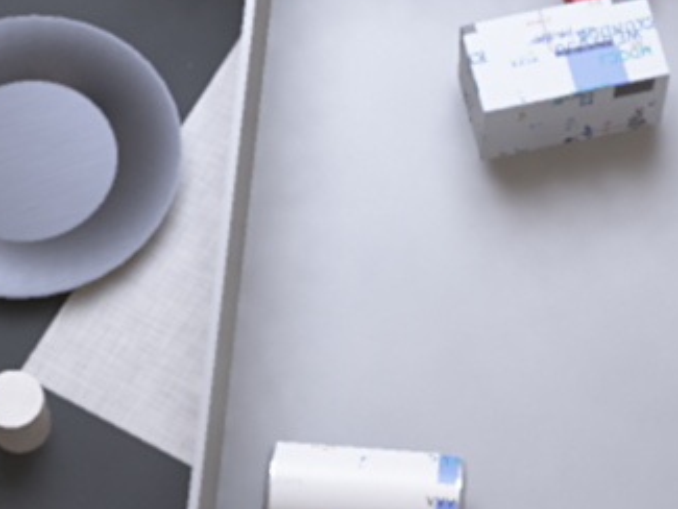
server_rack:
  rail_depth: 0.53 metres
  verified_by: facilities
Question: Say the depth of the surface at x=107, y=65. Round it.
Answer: around 1.9 metres

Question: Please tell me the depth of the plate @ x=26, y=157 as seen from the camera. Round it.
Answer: around 1.9 metres

